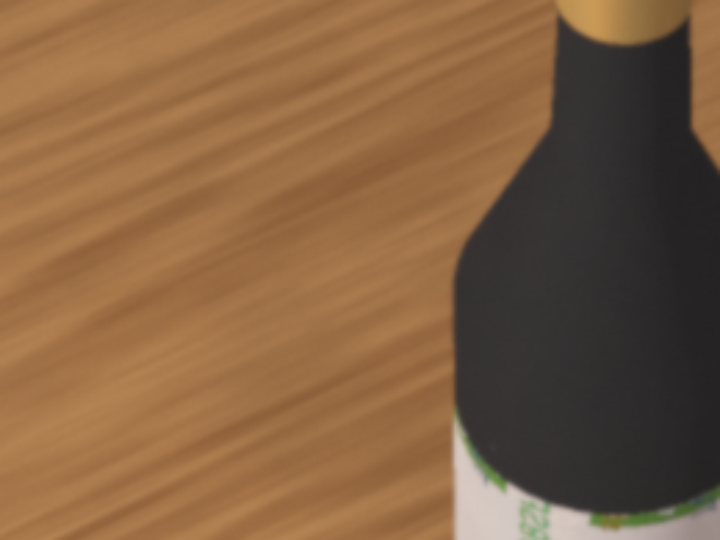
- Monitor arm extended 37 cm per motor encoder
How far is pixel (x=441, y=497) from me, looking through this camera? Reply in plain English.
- The range from the camera to pixel (x=441, y=497) is 131.2 cm.
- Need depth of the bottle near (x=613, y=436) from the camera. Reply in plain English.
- The depth of the bottle near (x=613, y=436) is 109.5 cm.
